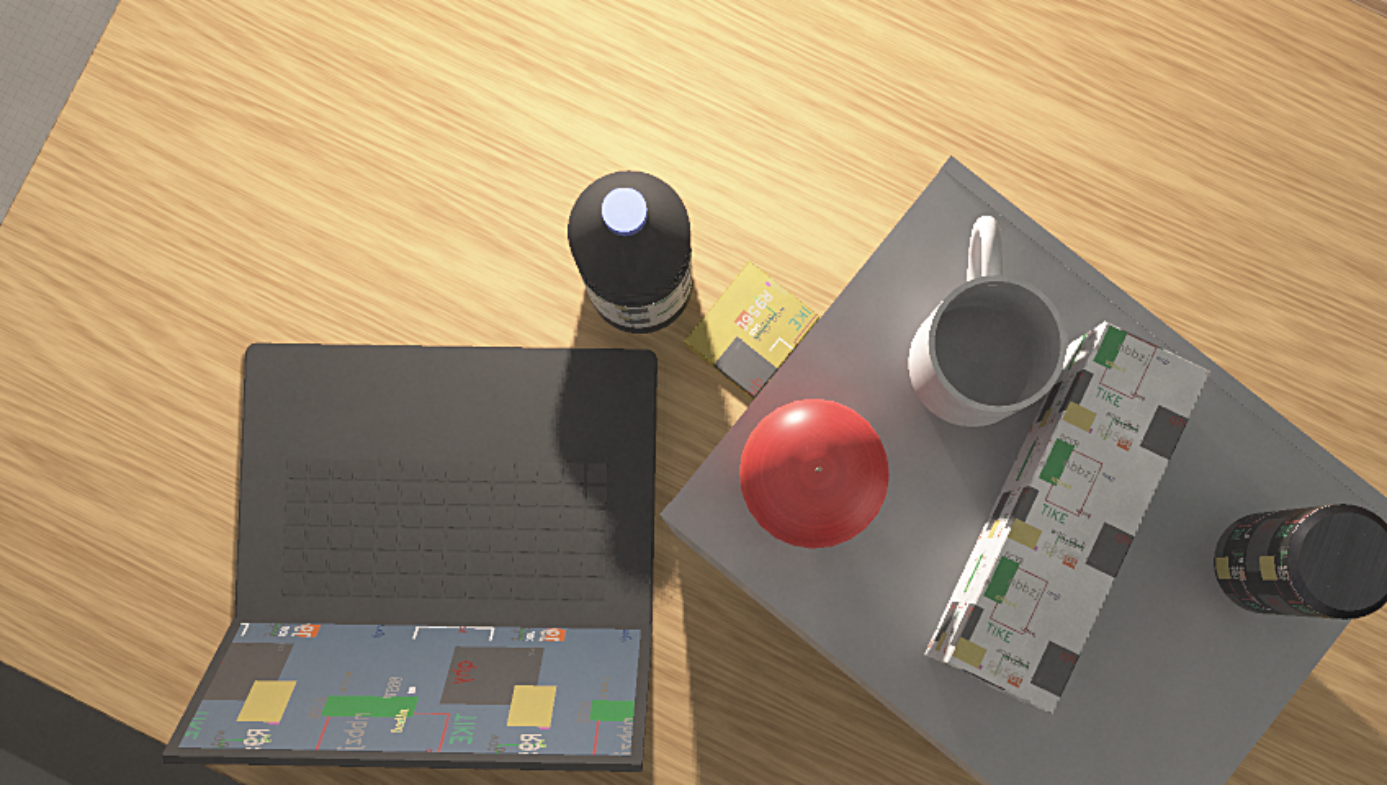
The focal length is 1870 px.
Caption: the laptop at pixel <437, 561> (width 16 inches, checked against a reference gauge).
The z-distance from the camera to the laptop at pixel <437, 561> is 71.9 inches.
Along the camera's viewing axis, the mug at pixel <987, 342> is 47 inches out.
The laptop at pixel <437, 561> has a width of 16 inches.
